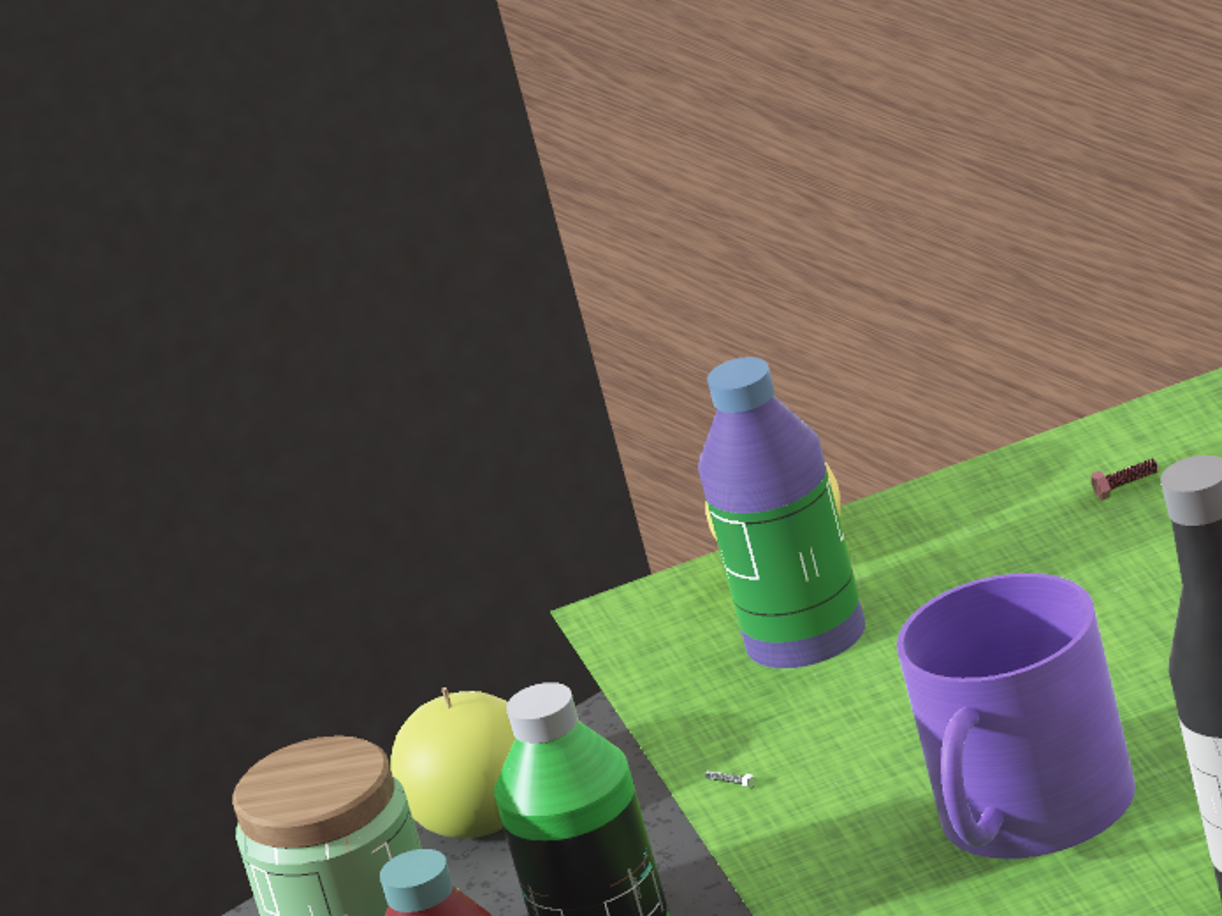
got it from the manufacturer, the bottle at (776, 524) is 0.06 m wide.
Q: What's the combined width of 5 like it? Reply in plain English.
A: That would be 0.3 m.
